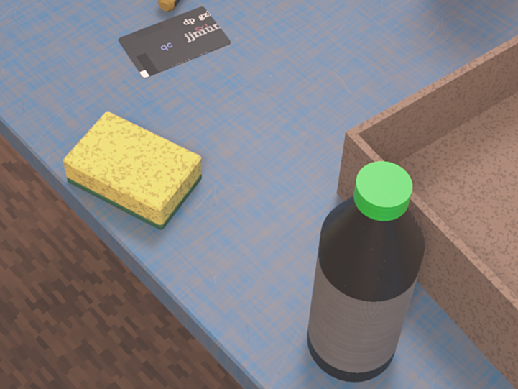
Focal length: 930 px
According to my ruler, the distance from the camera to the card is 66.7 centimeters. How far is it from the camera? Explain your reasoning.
Depth ≈ 66.7 cm (your figure)
Answer: 66.7 cm
